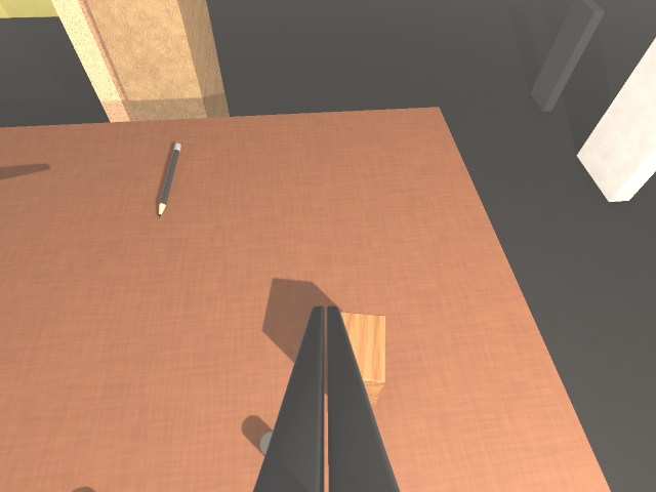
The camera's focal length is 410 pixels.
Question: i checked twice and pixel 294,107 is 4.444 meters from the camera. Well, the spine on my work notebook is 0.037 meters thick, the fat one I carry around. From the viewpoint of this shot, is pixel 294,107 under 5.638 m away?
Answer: Yes.

